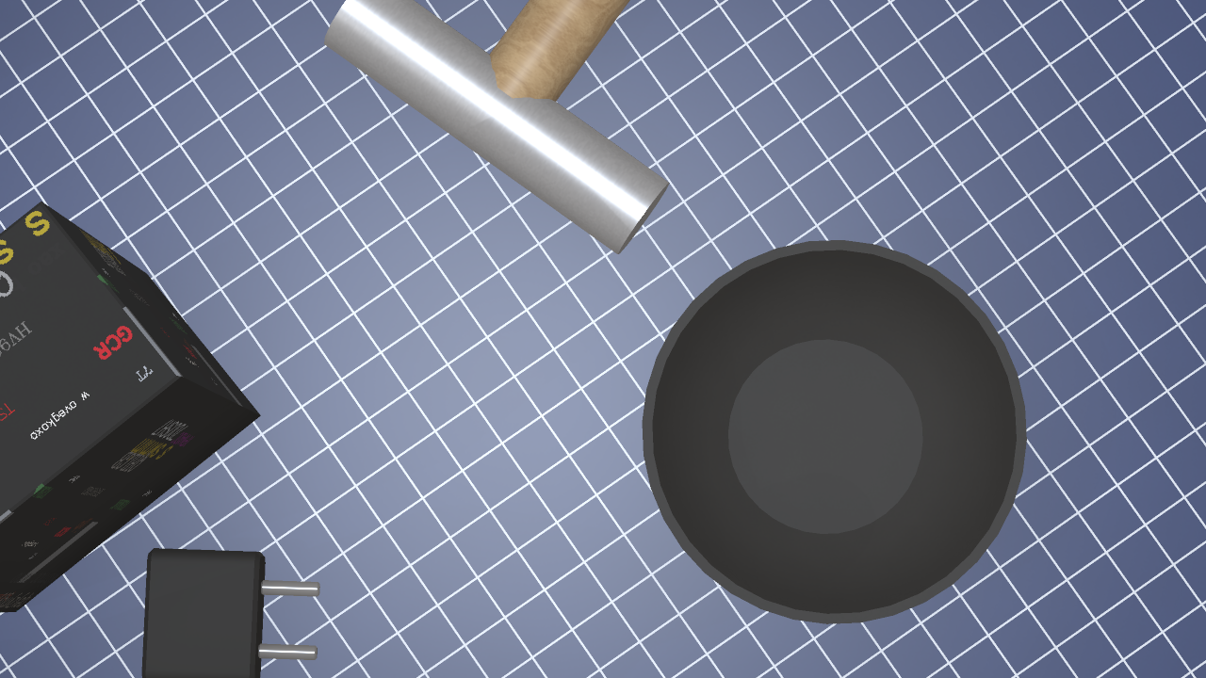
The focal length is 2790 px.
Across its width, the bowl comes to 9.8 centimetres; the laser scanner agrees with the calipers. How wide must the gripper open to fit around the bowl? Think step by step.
True size ≈ 9.8 cm (from the question)
No estimate is needed, so the answer is 9.8 cm.
